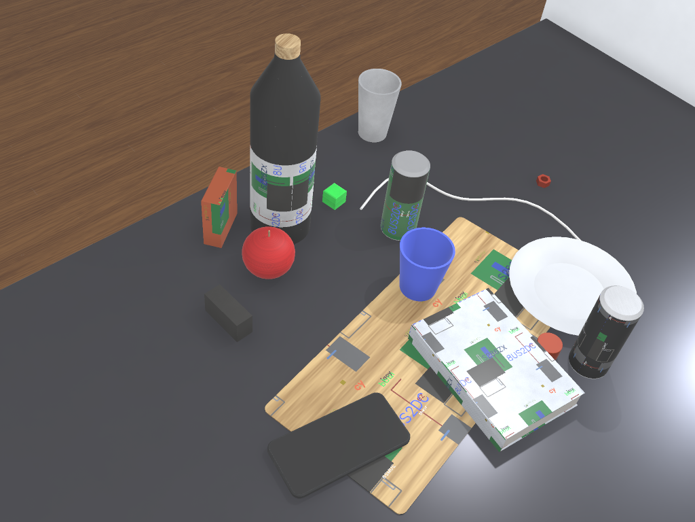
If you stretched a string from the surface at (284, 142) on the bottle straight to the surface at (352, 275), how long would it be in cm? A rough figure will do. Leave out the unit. 22
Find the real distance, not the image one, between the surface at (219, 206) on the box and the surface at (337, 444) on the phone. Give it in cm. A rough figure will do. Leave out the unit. 35
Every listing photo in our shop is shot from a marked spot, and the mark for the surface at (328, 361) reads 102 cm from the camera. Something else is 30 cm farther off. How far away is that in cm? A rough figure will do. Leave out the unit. 132
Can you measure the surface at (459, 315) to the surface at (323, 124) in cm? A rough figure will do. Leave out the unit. 133
